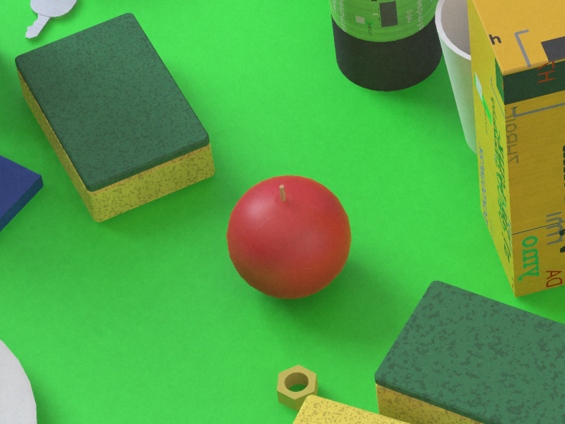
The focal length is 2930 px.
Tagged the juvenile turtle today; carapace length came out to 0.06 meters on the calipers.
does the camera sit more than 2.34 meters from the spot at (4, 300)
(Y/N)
N.
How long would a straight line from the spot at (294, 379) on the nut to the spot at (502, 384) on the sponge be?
0.12 meters.
